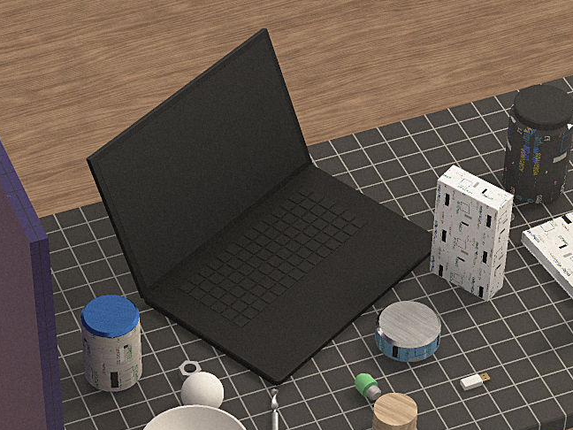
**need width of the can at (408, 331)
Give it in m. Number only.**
0.08

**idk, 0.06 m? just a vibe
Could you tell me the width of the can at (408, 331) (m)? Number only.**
0.08

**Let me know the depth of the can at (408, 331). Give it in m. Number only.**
2.99

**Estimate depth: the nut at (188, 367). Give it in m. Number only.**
2.98

